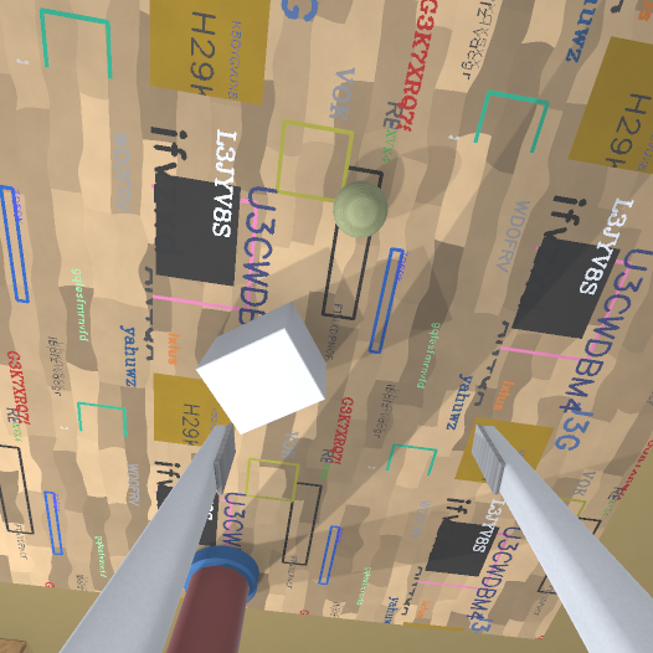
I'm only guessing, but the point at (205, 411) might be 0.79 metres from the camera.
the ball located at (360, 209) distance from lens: 0.294 metres
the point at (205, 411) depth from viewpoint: 0.409 metres
